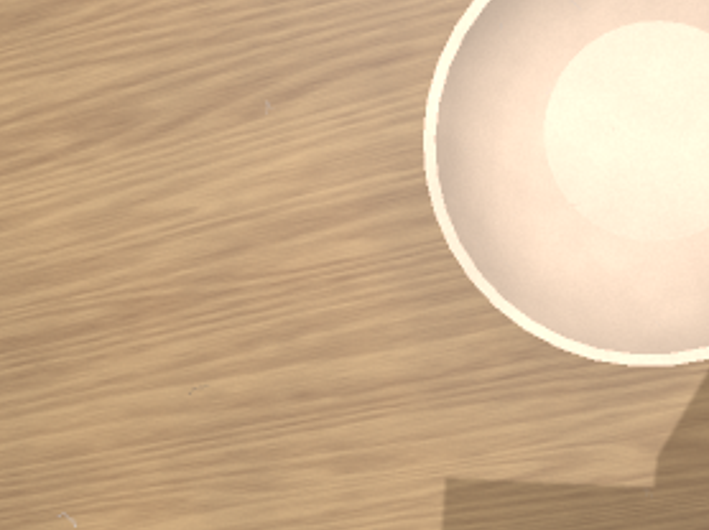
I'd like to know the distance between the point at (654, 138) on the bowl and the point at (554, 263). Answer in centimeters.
4
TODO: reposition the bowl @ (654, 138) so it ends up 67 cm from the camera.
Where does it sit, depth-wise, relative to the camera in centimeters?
40
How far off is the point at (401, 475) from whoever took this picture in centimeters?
43.9
